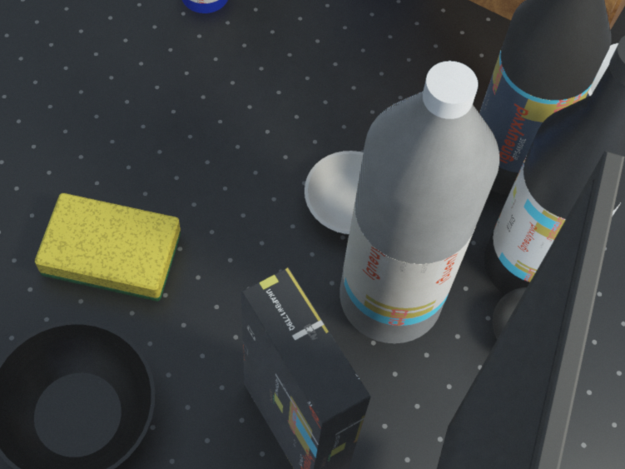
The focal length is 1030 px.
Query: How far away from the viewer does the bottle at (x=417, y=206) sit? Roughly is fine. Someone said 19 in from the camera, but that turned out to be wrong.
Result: 26 in
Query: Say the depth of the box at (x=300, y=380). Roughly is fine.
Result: 25 in
